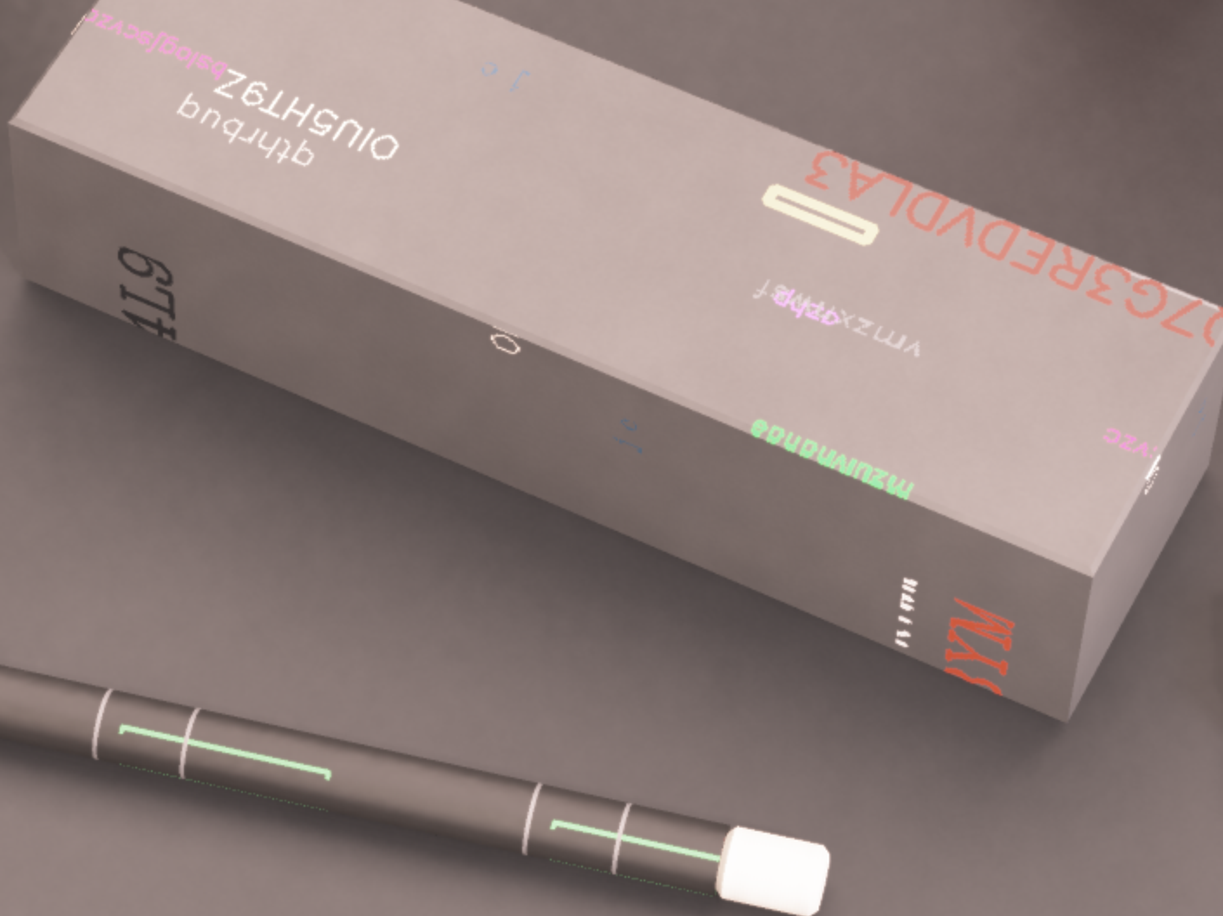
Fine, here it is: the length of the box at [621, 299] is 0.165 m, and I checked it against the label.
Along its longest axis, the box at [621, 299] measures 0.165 m.
